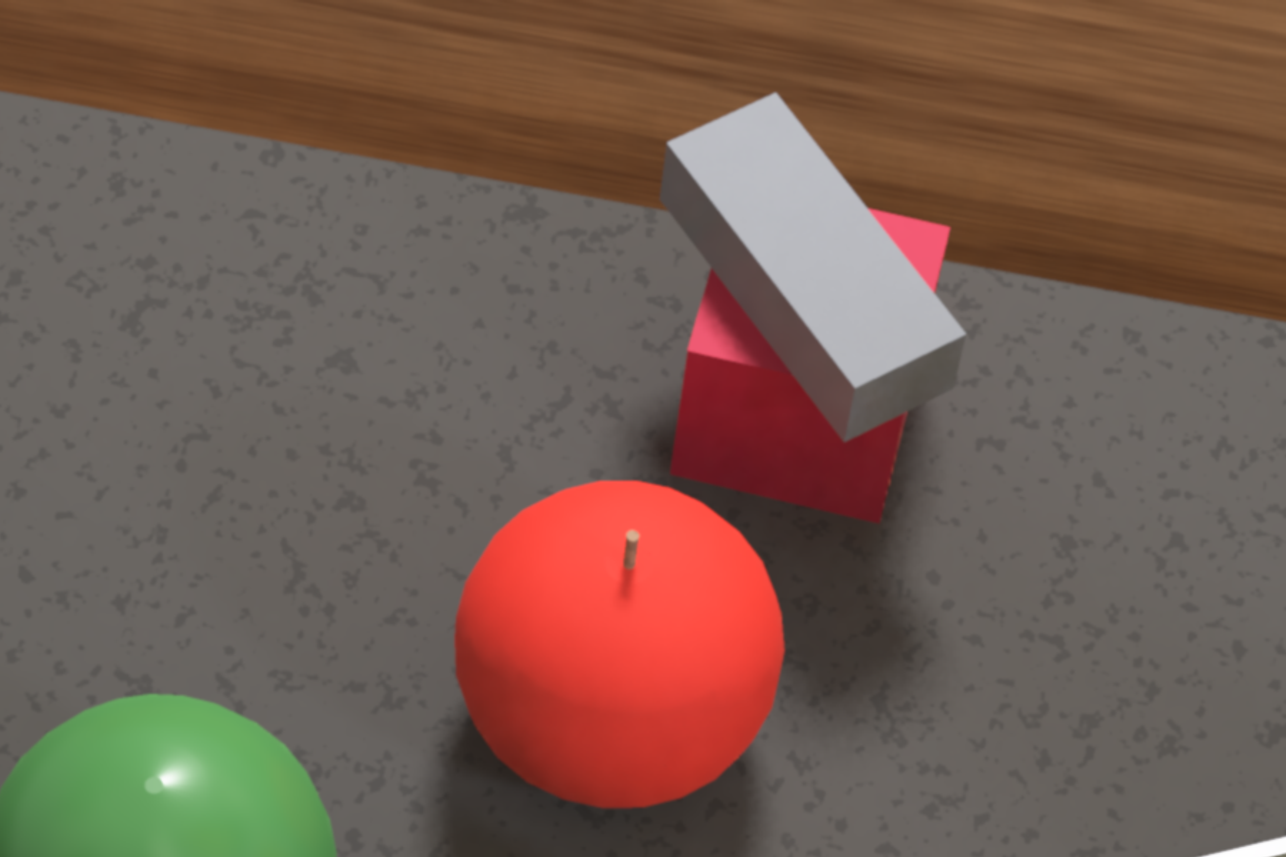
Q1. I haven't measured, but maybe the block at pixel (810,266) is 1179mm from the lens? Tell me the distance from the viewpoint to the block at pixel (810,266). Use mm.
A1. 859mm

